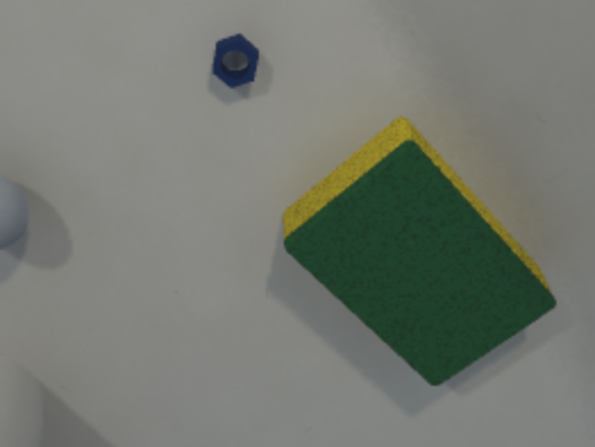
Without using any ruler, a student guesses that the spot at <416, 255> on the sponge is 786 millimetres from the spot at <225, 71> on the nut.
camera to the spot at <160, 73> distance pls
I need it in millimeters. about 364 millimetres
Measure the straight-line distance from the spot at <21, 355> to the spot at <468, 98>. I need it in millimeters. about 230 millimetres
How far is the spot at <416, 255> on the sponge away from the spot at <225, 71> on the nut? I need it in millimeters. about 103 millimetres
